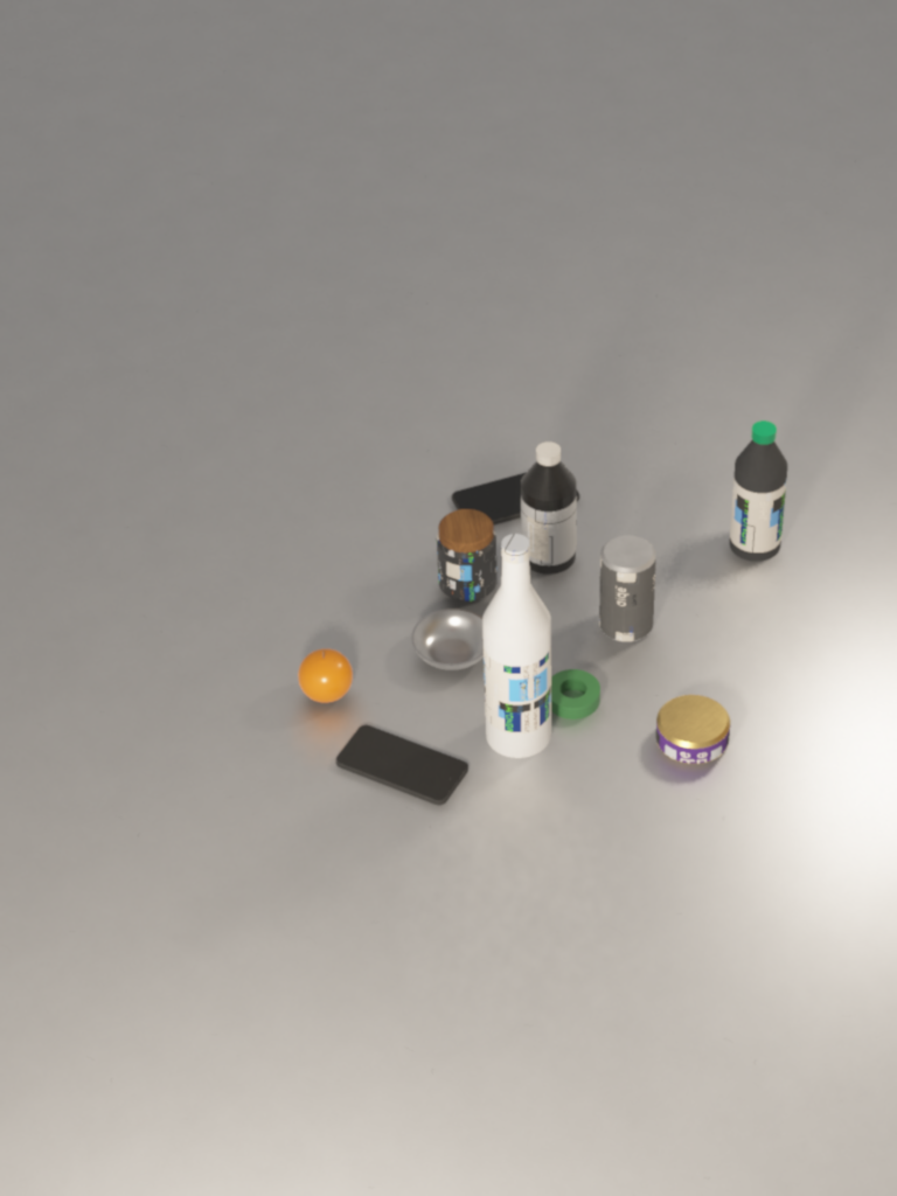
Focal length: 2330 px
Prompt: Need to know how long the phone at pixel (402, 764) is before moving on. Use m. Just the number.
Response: 0.14

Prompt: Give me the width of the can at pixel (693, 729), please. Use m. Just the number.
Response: 0.08

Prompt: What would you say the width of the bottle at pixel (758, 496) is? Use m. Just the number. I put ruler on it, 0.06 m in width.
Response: 0.06

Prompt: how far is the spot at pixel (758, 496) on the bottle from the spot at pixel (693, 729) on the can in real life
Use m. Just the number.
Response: 0.33

